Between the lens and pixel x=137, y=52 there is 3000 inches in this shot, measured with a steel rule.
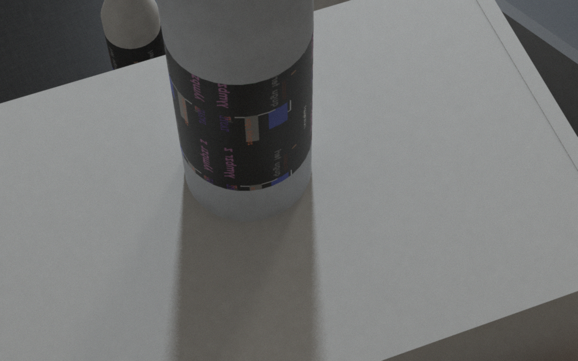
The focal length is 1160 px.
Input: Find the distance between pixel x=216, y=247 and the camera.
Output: Approx. 30 inches.
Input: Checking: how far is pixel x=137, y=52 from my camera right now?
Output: About 48 inches, going by the photo. Is 3000 inches a typo?
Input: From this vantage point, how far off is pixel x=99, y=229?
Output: Approx. 31 inches.
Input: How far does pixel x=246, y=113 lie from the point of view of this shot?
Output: Approx. 27 inches.
